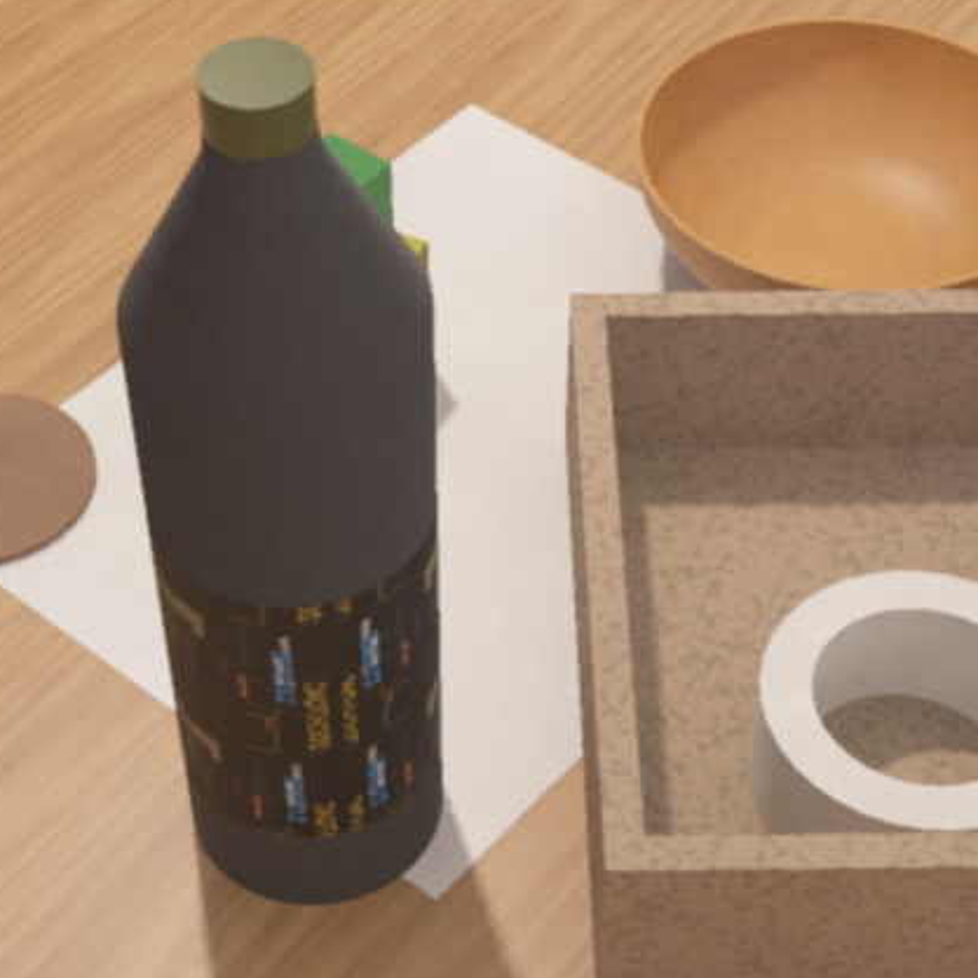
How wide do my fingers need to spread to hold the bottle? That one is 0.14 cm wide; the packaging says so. I think there's been a mix-up: it looks like 8.3 cm, not 0.14 cm.
